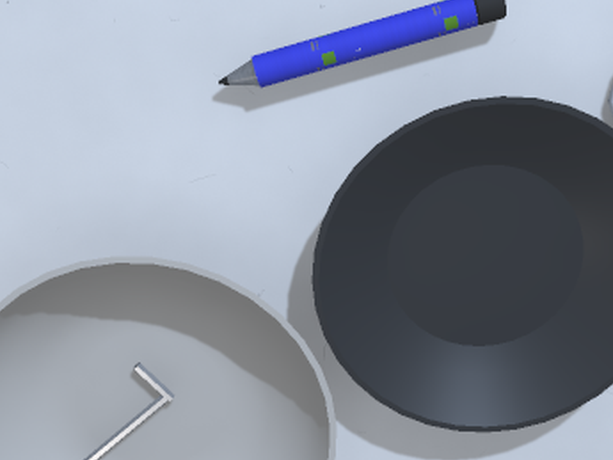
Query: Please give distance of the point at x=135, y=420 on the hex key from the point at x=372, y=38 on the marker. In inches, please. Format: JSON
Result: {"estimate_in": 8.2}
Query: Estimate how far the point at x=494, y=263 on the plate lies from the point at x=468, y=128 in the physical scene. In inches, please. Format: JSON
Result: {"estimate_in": 2.7}
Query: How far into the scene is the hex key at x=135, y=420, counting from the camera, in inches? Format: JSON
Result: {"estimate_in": 18}
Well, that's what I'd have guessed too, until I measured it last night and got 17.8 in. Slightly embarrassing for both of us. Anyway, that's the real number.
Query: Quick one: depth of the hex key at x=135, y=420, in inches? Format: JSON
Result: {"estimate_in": 17.8}
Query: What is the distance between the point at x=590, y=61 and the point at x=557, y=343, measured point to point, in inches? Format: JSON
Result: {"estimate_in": 4.9}
